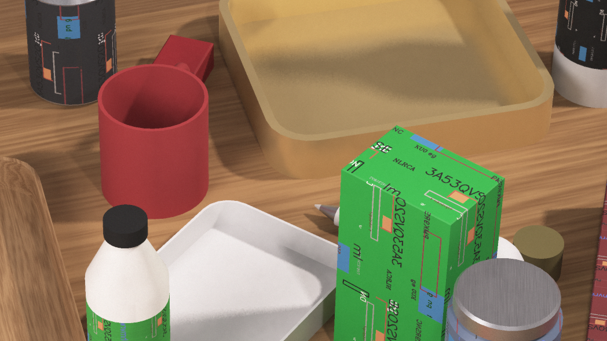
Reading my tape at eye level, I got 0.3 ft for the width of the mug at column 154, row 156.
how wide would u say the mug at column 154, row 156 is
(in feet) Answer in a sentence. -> For the mug at column 154, row 156, the width is 0.3 ft.
